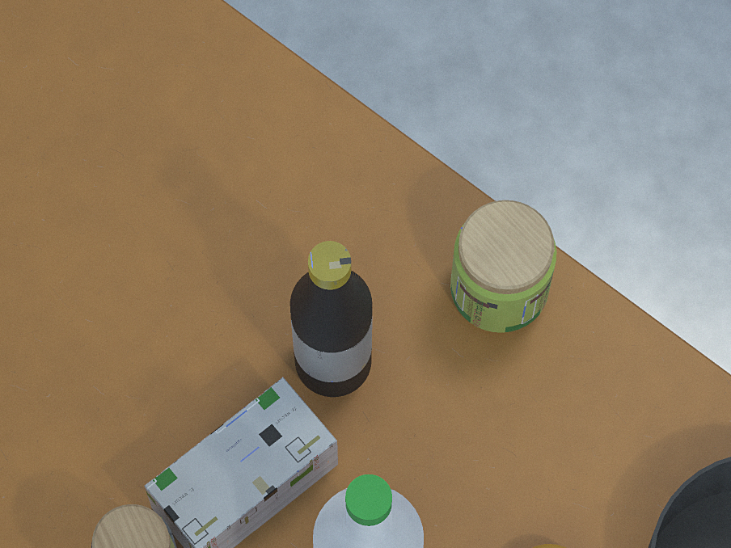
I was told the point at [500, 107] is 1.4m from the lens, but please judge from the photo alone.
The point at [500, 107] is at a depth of 2.9m.
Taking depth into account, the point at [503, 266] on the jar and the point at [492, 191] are 1.1m apart.
